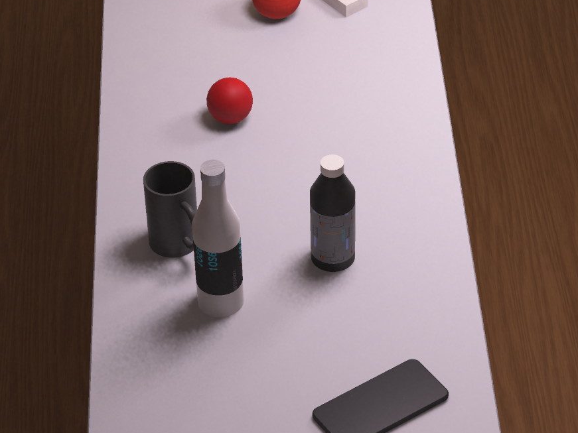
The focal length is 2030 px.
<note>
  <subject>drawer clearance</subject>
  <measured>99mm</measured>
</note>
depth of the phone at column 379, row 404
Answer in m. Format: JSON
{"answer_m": 2.49}
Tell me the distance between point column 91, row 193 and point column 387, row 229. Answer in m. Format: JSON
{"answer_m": 1.28}
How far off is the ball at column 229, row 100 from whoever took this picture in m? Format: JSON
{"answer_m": 2.85}
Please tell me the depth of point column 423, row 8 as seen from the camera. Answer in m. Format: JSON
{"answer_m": 3.08}
